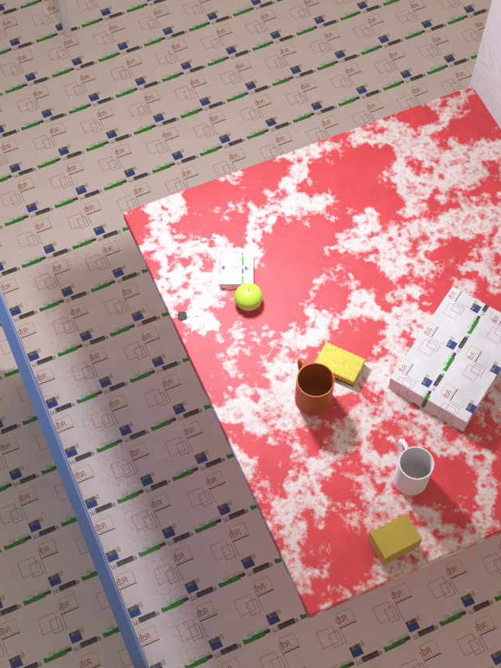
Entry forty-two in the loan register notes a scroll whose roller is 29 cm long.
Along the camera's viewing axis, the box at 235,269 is 276 cm out.
